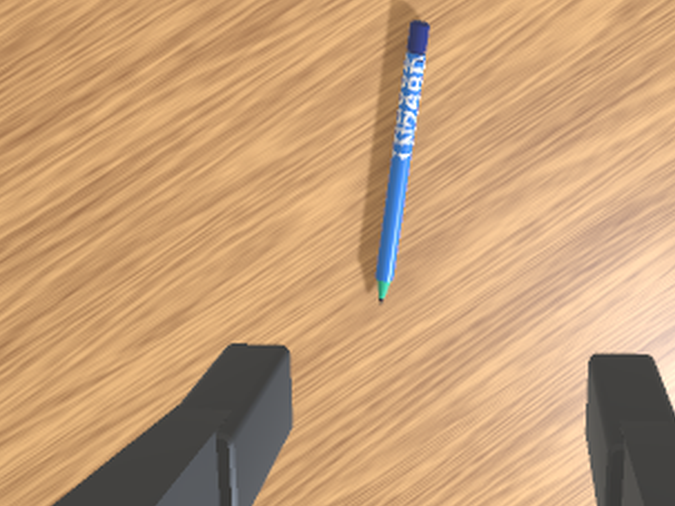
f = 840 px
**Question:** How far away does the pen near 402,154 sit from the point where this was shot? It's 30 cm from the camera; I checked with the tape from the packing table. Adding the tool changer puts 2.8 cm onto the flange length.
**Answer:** 30 cm

